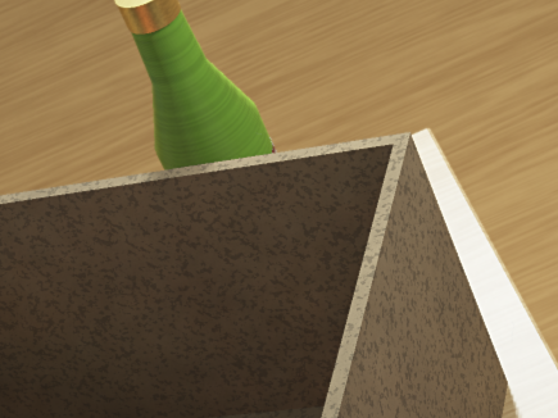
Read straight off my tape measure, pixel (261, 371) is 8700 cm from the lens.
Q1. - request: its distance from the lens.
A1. 8700 cm can't be right. It looks like about 110.6 cm.

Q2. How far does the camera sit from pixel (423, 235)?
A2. 98.4 cm

